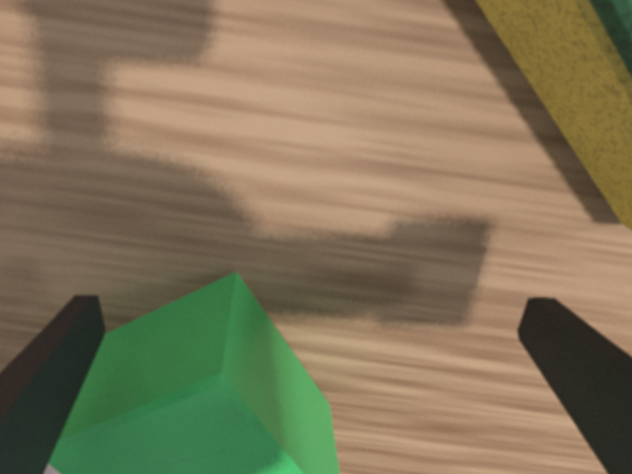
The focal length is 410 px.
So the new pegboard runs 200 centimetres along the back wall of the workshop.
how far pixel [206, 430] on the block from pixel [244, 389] 1.2 centimetres
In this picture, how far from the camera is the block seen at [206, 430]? 8.8 centimetres
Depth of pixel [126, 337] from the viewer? 11.3 centimetres
